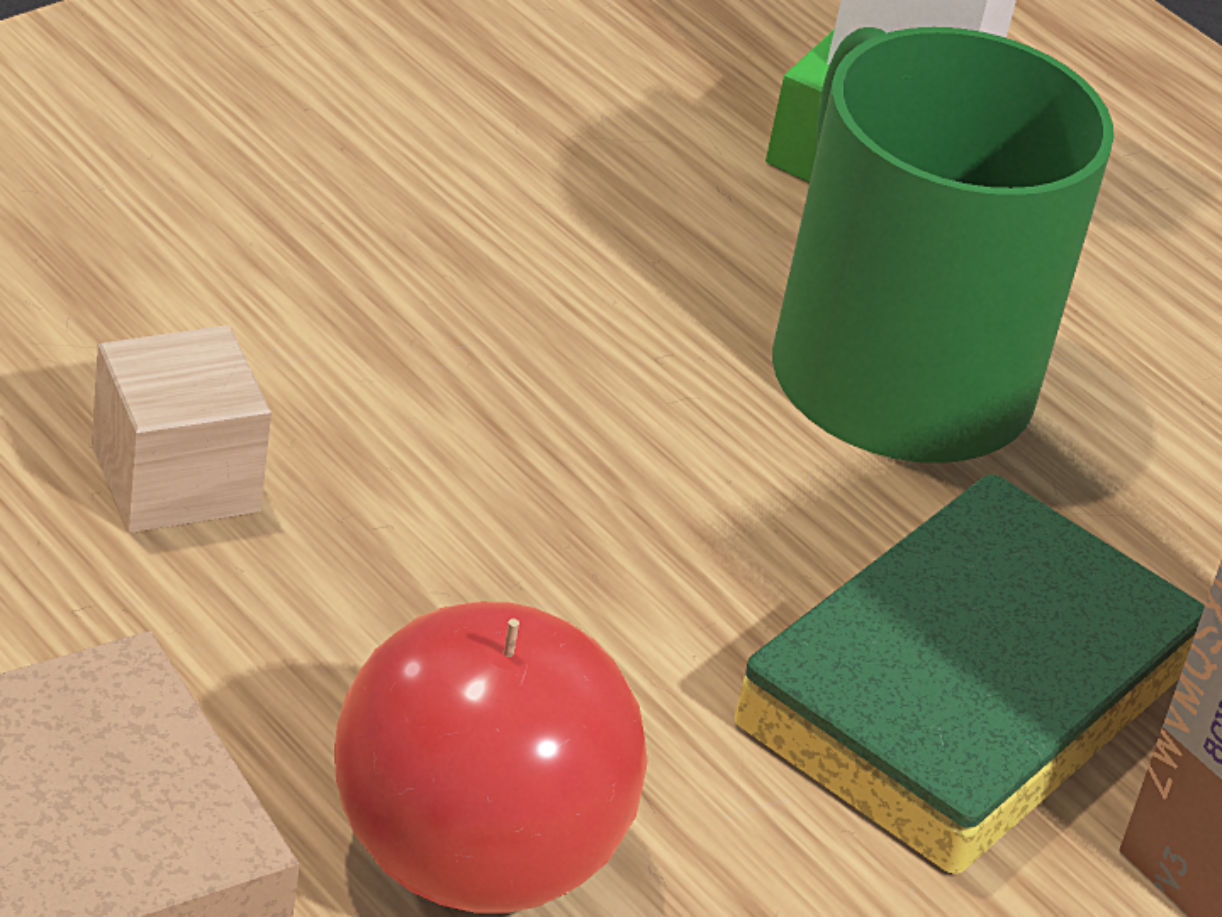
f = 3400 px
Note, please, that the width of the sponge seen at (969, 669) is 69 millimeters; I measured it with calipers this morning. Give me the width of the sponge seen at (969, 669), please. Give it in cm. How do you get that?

Real size = 6.9 cm (as stated)
There's nothing to calculate: the width is 6.9 cm.
